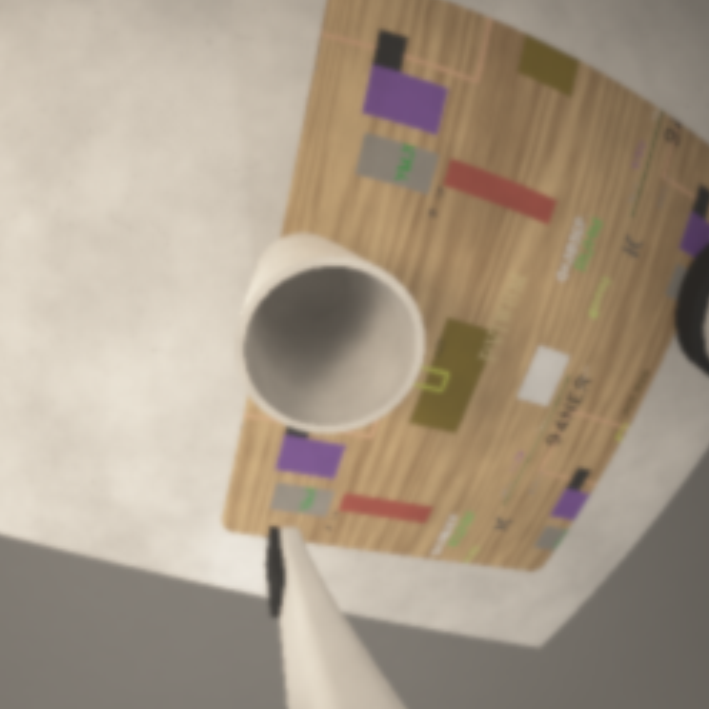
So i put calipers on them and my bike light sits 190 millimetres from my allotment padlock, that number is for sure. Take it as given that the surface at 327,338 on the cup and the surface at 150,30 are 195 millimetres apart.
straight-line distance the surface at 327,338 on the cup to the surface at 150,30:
195 millimetres
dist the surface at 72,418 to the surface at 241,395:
114 millimetres
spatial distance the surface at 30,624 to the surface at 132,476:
1783 millimetres
